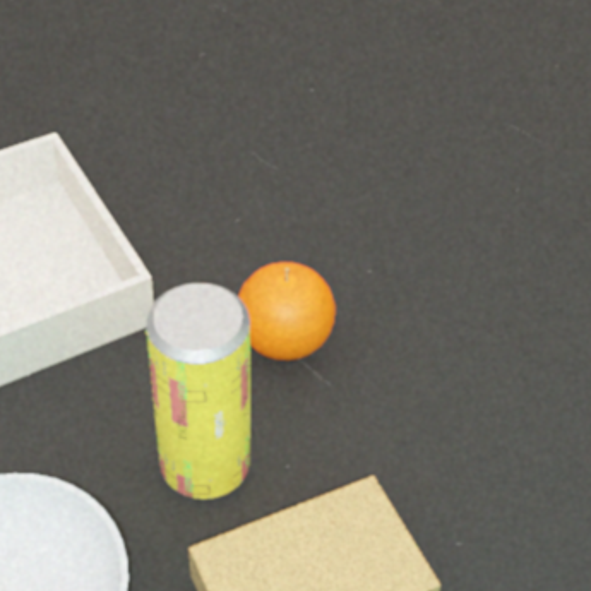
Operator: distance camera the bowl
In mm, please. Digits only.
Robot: 581
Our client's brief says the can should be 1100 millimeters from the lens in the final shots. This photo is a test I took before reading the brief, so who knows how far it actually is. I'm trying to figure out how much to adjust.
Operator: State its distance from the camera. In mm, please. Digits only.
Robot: 537
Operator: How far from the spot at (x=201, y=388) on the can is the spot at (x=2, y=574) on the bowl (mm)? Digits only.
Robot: 160
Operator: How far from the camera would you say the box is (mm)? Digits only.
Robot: 547
